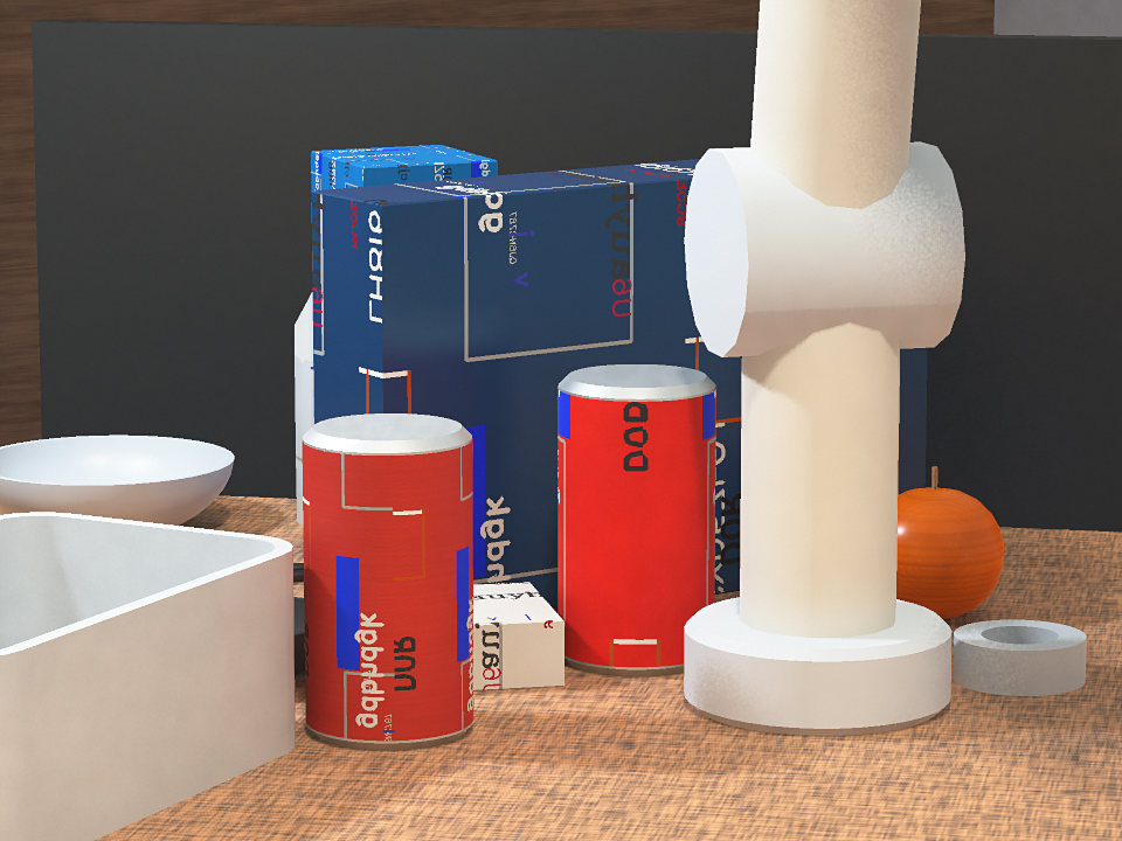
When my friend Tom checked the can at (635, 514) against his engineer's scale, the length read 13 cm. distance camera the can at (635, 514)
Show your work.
Physical size = 13.0 cm (given)
Edge pixels: (636, 365), (636, 675)
Size in pixels = 675 - 365 = 310 px
Focal length ≈ 3900 px
Depth = focal length · physical size / size in pixels = 3900 · 13.0 / 310 = 163.5 cm
